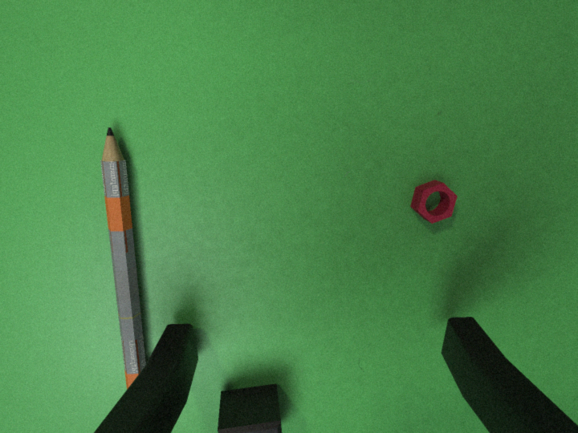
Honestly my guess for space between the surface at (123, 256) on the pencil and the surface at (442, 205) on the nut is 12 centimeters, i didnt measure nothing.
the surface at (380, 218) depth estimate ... 13.8 centimeters.
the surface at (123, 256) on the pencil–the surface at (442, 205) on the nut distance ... 11.2 centimeters.
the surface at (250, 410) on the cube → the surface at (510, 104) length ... 14.3 centimeters.
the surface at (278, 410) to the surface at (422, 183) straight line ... 9.7 centimeters.
